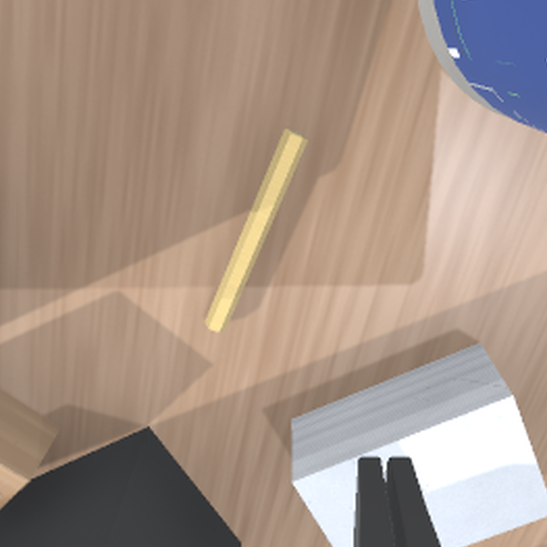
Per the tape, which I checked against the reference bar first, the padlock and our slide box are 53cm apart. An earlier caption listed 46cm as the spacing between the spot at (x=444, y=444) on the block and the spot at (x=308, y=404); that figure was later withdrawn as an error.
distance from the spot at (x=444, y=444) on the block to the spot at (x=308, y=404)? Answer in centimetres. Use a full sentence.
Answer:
From the spot at (x=444, y=444) on the block to the spot at (x=308, y=404) it is 4.2cm.
